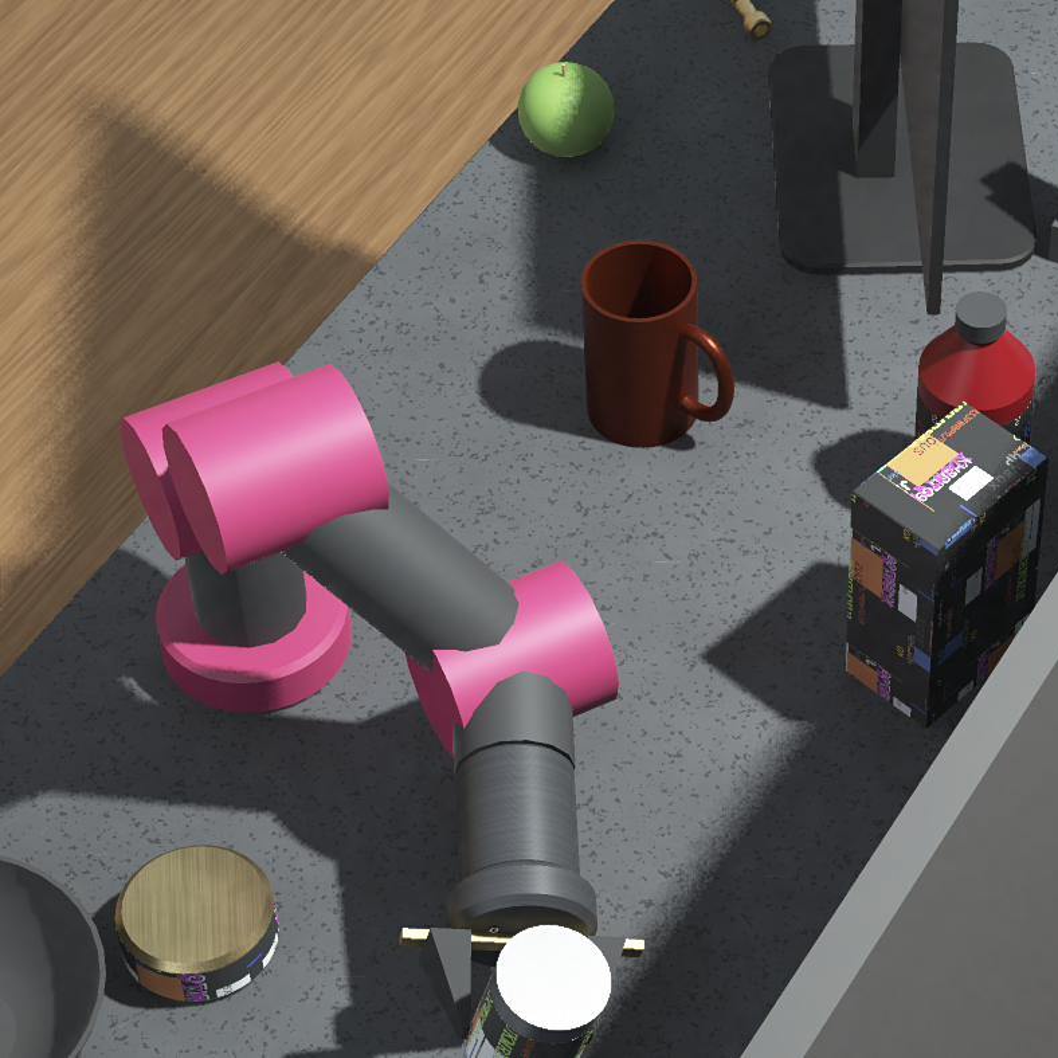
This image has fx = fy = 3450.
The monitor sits 2.29 meters from the camera.
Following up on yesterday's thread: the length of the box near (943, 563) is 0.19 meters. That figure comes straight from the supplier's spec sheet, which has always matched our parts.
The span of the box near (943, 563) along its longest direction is 0.19 meters.
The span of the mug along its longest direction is 0.12 meters.
